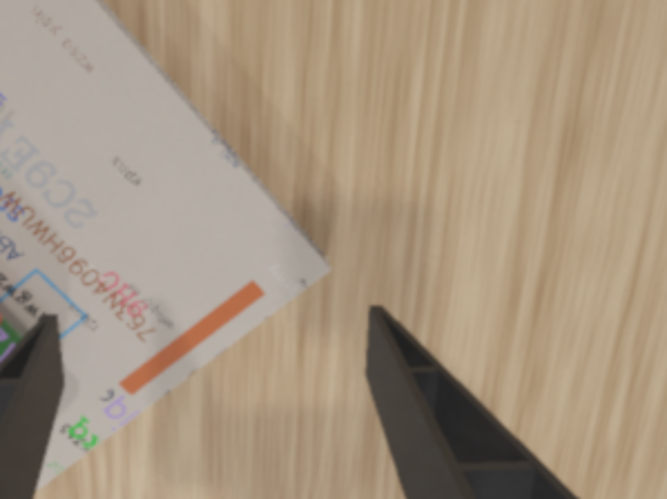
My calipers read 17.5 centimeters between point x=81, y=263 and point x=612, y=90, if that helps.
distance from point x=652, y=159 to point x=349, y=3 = 11.4 centimeters.
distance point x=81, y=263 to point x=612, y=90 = 17.5 centimeters.
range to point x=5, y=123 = 21.6 centimeters.
